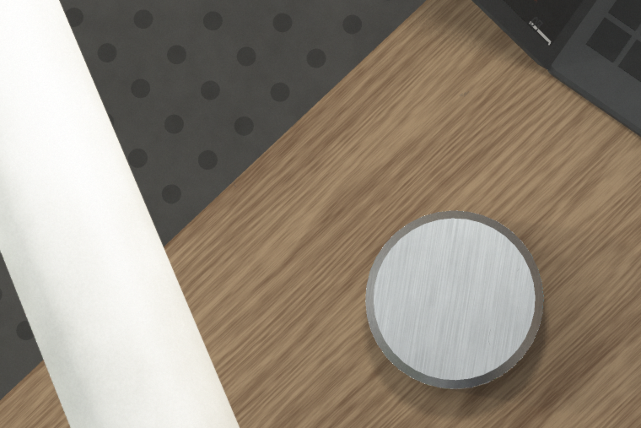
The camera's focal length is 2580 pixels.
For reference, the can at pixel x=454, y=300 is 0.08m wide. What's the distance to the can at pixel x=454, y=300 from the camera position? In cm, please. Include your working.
Real span ~ 8.0 cm (from the question)
Opposite edges: (391, 362), (517, 237)
Span in the image = sqrt((517 - 391)**2 + (362 - 237)**2) = 177 px
Distance from the camera = focal length * real span / span in the image = 2580 * 8.0 / 177 = 116.6 cm
